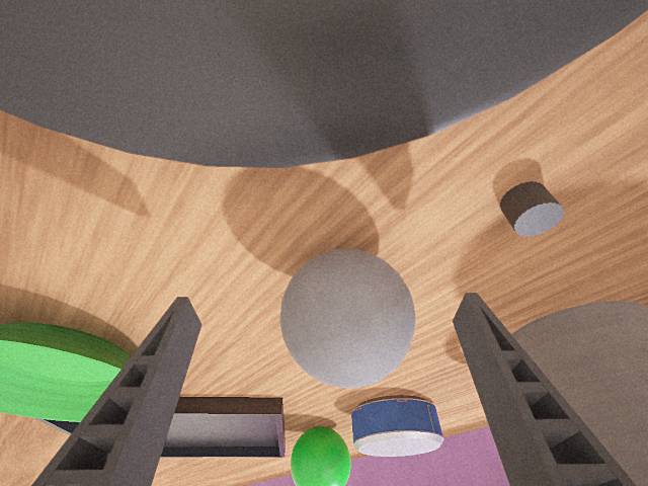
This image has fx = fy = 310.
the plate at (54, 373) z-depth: 22.8 cm
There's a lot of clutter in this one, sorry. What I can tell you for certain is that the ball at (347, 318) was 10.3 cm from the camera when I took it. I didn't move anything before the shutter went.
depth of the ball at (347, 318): 10.3 cm
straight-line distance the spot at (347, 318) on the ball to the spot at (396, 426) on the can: 21.7 cm
